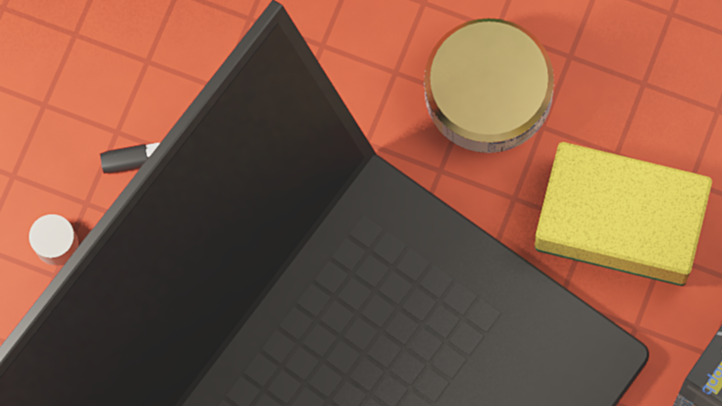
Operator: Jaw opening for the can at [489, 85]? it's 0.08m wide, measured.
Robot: 0.08m
